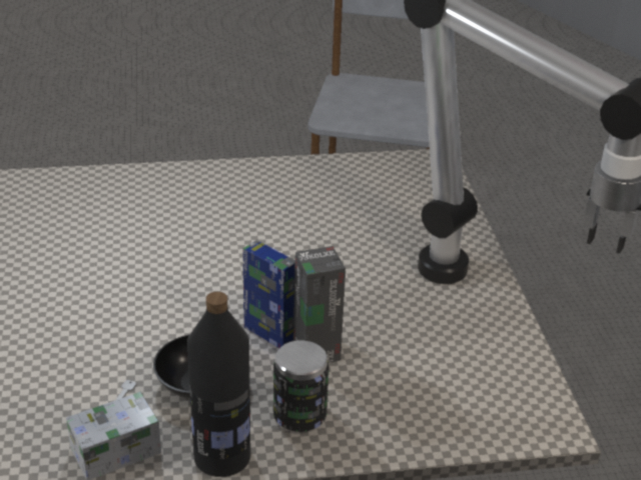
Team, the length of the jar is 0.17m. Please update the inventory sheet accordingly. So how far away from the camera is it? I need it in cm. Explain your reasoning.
Real span = 17.0 cm (your figure)
Edge pixels: (301, 341), (301, 431)
Span in pixels = 431 - 341 = 90 px
Focal length ≈ 1040 px
Distance from the camera = focal length * real span / span in pixels = 1040 * 17.0 / 90 = 196.4 cm
